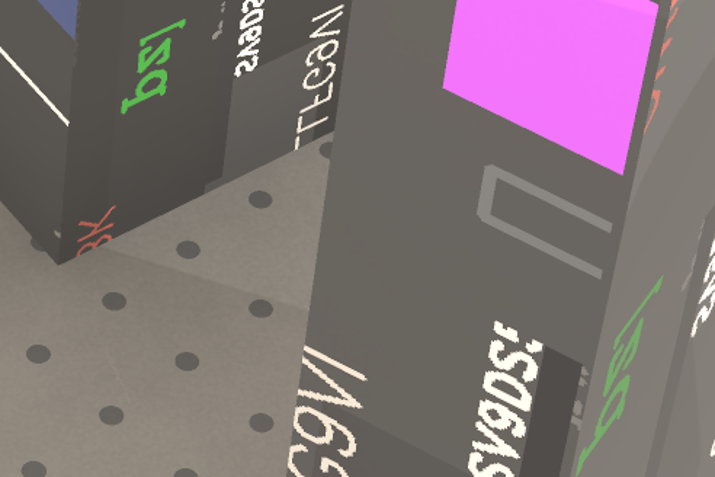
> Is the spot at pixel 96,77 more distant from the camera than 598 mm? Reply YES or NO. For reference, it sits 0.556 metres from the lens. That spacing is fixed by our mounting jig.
NO
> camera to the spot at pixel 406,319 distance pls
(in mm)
The camera is 453 mm from the spot at pixel 406,319.
